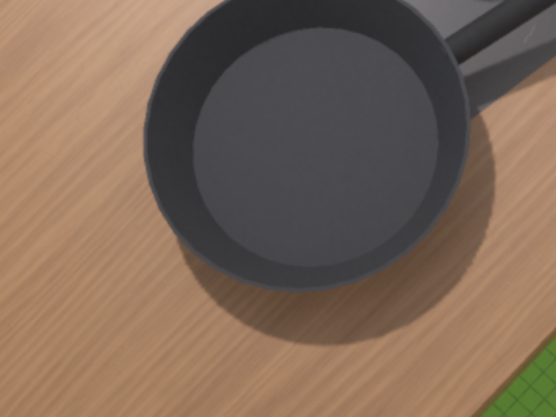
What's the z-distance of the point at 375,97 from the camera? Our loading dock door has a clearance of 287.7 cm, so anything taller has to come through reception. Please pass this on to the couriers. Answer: 112.9 cm.
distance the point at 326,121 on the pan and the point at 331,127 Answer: 0.6 cm.
